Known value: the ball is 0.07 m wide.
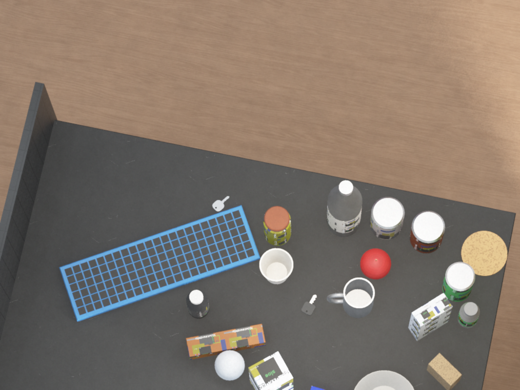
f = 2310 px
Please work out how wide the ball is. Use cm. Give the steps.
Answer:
True size = 7.0 cm (as stated)
So the width is 7.0 cm.
